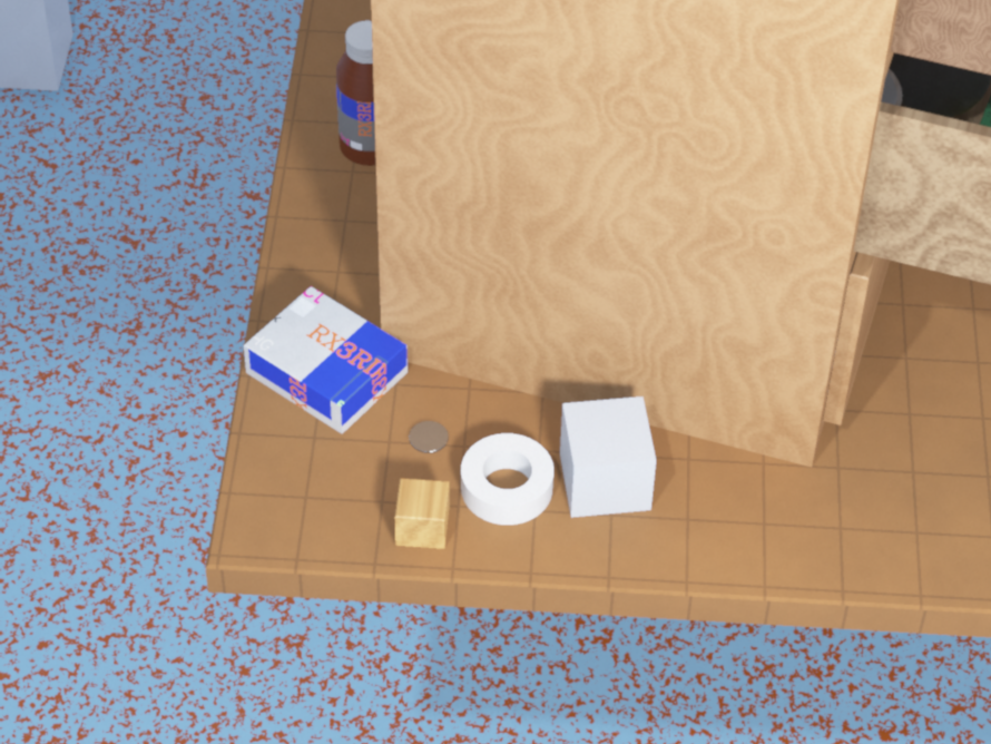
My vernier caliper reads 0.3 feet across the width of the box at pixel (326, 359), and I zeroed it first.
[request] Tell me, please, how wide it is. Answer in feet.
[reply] 0.3
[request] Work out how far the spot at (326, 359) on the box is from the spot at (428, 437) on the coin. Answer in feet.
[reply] 0.3
